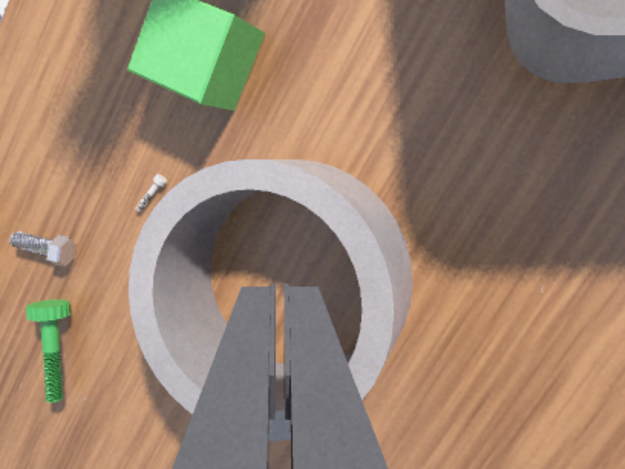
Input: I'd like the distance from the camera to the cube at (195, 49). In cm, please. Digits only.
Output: 21.5
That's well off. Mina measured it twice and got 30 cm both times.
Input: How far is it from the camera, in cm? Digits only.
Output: 30
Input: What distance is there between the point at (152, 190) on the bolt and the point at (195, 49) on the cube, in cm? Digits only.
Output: 9.9
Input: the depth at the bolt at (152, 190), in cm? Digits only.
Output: 36.3
